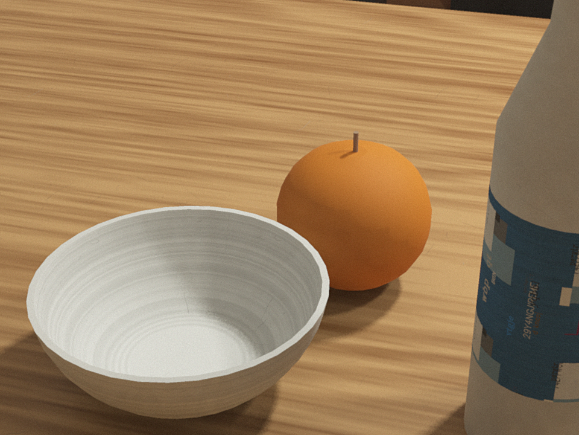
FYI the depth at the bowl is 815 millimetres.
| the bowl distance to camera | 815 millimetres |
